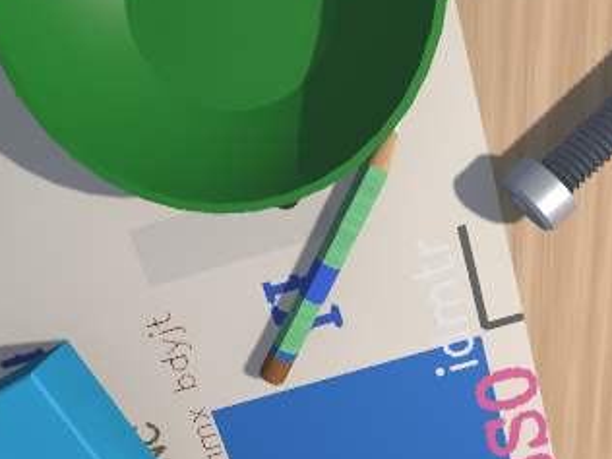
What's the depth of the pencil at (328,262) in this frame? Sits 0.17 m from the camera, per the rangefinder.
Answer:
0.17 m
